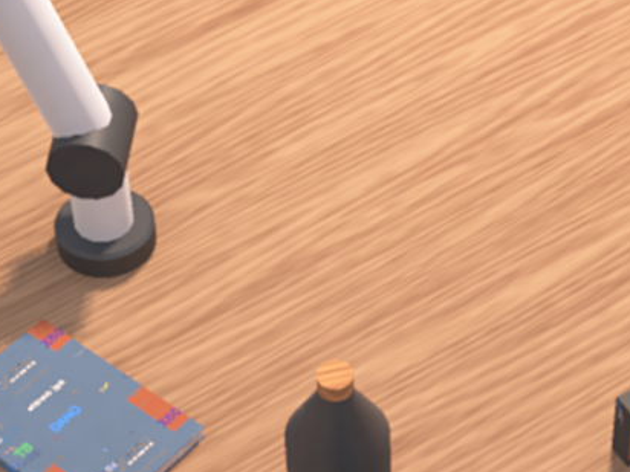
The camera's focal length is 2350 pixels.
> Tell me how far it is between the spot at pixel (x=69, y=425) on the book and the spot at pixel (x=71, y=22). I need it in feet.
Around 1.9 feet
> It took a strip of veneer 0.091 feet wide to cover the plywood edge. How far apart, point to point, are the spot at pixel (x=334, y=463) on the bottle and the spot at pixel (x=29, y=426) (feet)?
Around 1.4 feet
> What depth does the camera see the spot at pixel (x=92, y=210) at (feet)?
Around 7.6 feet
